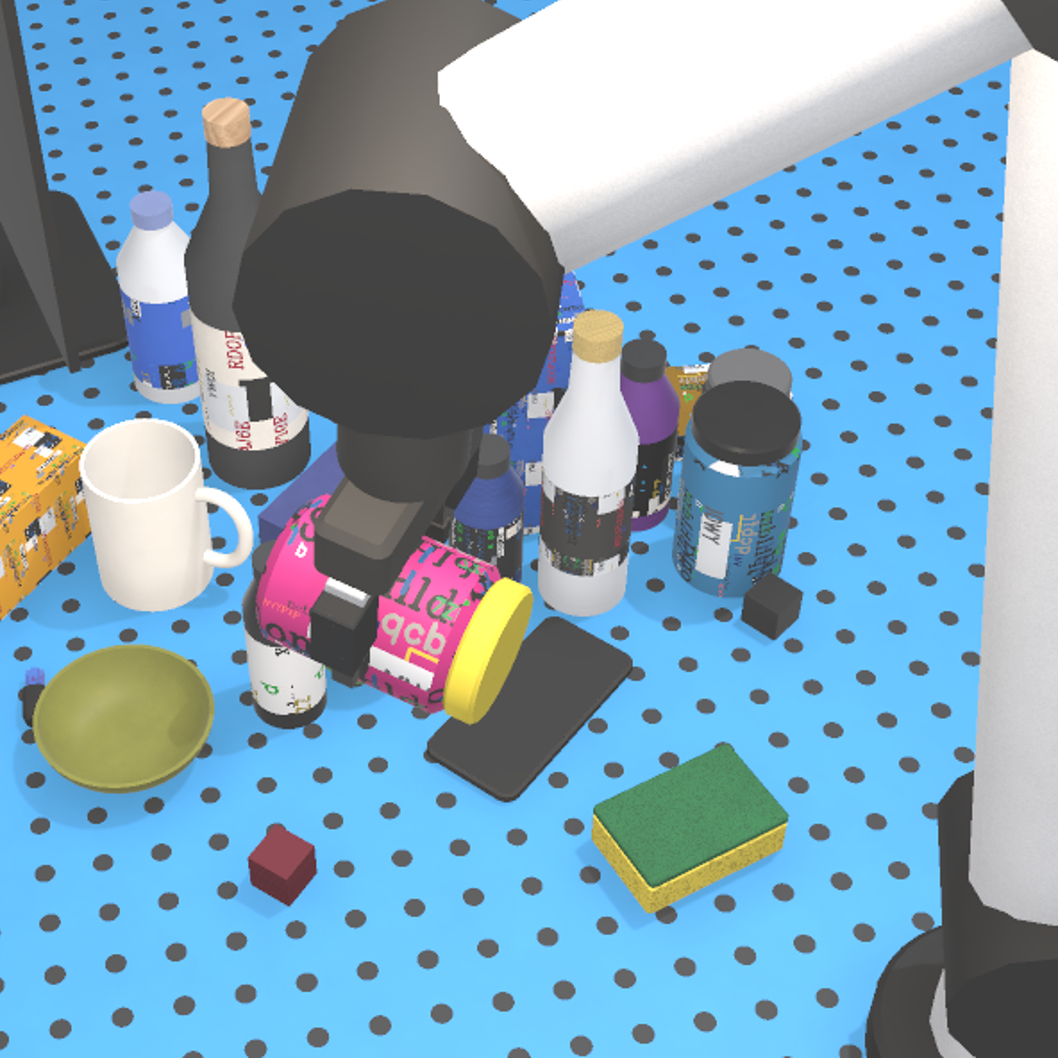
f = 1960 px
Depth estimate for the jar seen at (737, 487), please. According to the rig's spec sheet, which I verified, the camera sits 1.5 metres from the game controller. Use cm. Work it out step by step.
Physical size: about 15.0 cm
Opposite edges: (721, 596), (752, 380)
Apparent size = sqrt((752 - 721)^2 + (596 - 380)^2) = 218 px
Distance from the camera = focal length * physical size / apparent size = 1960 * 15.0 / 218 = 134.9 cm
